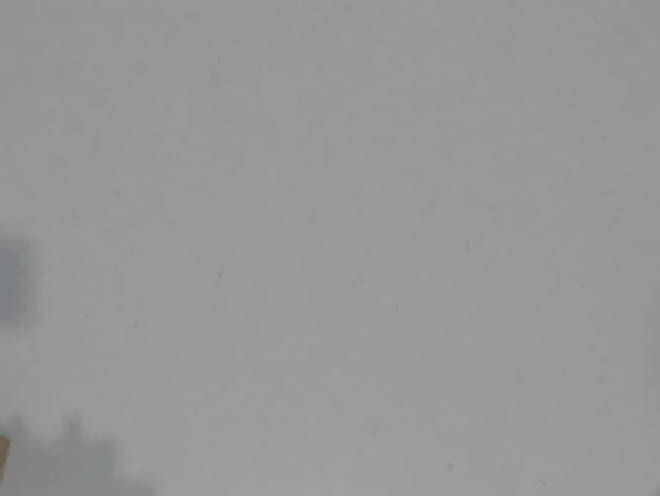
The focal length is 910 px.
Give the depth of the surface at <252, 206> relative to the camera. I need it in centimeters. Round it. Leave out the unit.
36
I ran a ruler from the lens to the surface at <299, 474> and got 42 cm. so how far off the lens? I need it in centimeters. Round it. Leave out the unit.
42
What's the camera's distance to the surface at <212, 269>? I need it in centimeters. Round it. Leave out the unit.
37
